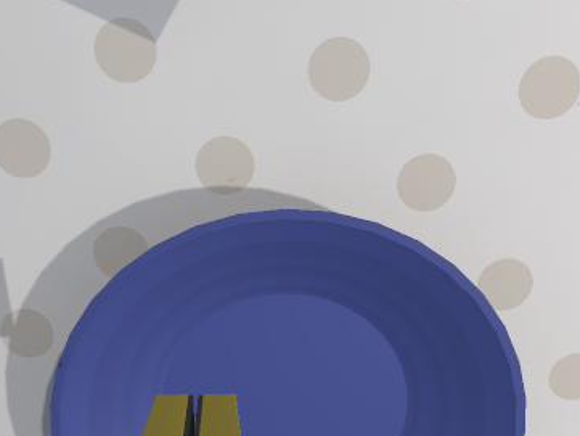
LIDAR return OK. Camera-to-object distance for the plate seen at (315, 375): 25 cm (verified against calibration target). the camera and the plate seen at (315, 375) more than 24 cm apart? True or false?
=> True.
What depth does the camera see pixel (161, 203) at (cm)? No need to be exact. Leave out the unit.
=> 23
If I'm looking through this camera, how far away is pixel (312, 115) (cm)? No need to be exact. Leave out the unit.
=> 23
